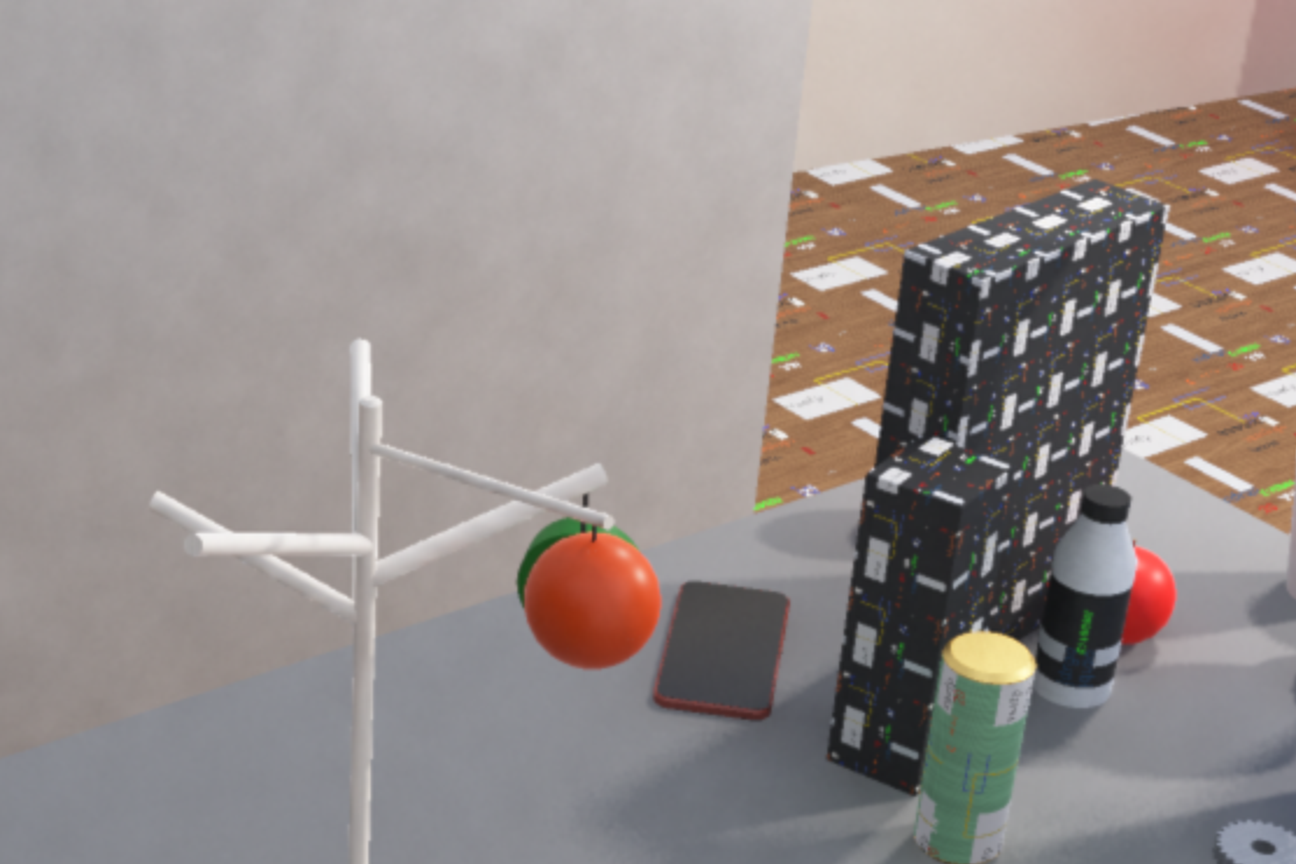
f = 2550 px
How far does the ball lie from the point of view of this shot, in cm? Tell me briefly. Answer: About 102.9 cm from the camera.
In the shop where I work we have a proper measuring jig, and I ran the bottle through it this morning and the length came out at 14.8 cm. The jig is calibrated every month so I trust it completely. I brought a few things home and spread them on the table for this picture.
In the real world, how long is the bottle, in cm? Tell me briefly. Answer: It's 14.8 cm long.
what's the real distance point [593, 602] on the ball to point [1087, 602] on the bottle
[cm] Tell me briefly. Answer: It comes to 66.1 cm.
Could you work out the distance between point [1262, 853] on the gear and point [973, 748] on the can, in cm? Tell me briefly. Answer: 21.3 cm
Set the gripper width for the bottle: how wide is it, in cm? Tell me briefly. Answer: 5 cm wide.
